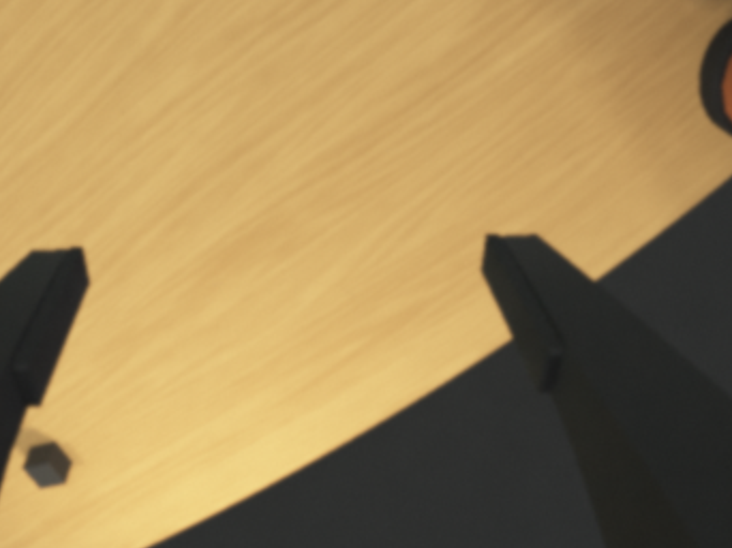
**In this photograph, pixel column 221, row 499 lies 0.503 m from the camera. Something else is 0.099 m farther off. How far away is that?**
0.602 m

